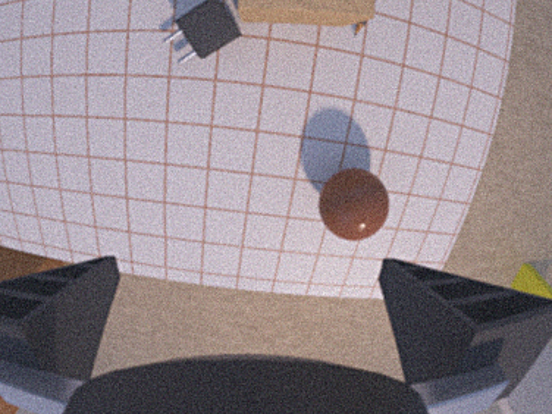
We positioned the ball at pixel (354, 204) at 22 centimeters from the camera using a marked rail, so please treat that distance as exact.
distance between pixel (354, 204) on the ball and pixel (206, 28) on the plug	15.9 centimeters
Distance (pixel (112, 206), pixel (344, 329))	167.8 centimeters
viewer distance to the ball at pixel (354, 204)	22 centimeters
